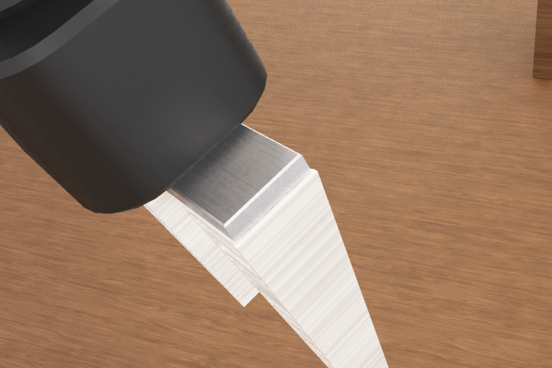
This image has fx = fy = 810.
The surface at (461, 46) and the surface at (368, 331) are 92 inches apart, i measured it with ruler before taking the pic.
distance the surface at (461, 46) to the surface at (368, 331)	92 inches.
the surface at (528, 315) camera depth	58 inches.
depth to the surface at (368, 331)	8 inches.
